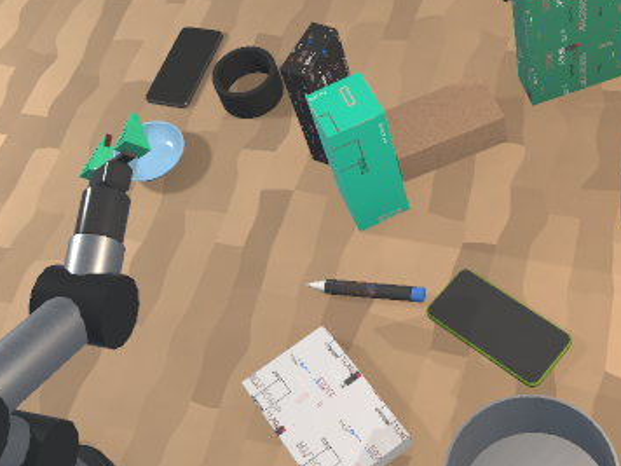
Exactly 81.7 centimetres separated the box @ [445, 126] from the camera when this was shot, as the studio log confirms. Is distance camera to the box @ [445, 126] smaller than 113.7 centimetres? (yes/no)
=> Yes.
